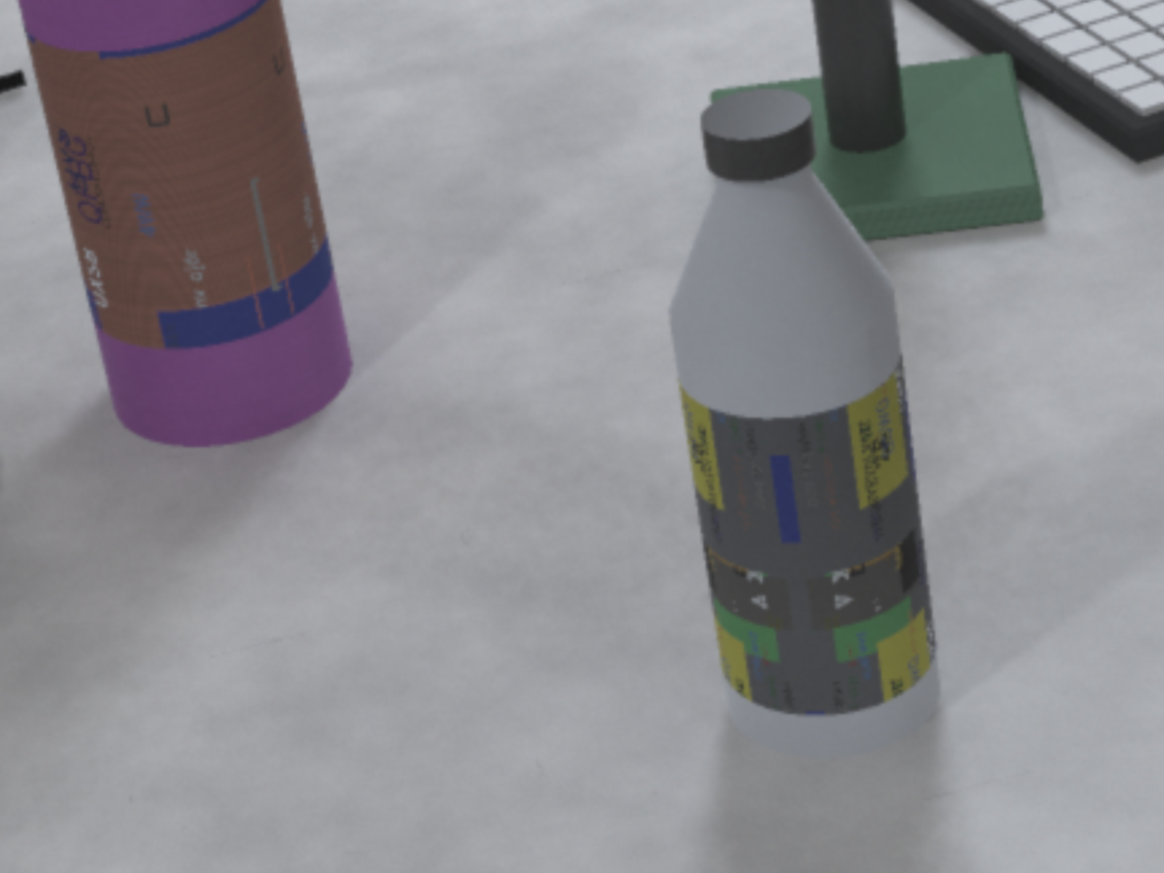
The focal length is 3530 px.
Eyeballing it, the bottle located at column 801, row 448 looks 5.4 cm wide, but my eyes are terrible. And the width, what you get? 6 cm
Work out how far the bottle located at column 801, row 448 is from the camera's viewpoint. 96.6 cm
